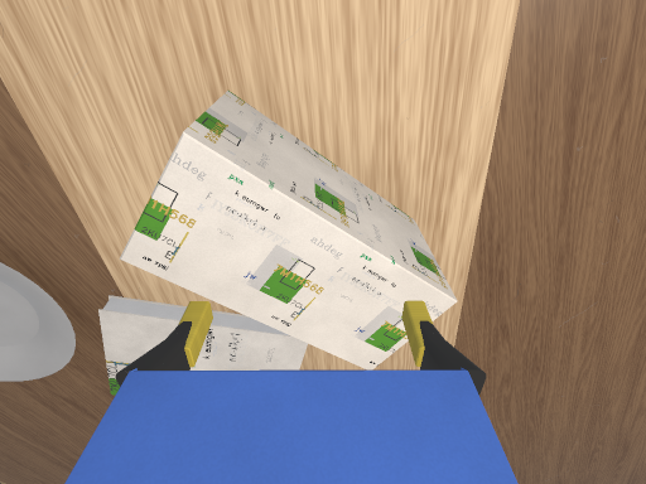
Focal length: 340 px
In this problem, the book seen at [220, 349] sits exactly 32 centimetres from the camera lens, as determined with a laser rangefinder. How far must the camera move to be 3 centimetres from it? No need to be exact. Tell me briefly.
That comes to 29 centimetres.

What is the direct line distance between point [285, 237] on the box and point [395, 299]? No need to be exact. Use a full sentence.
The direct distance between point [285, 237] on the box and point [395, 299] works out to 7 centimetres.

